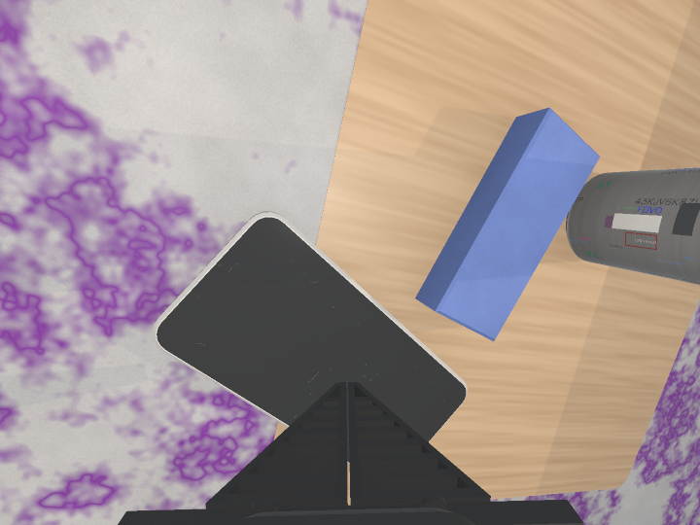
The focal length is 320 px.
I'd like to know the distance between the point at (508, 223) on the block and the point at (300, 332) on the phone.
The direct distance between the point at (508, 223) on the block and the point at (300, 332) on the phone works out to 110 mm.
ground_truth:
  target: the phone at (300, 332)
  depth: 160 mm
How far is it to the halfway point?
That would be 80 mm.
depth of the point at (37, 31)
In camera coordinates, the point at (37, 31) has a depth of 117 mm.
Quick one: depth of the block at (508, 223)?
The depth at the block at (508, 223) is 163 mm.
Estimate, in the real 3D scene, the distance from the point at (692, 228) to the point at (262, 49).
Straight-line distance, the point at (692, 228) to the point at (262, 49): 207 mm.
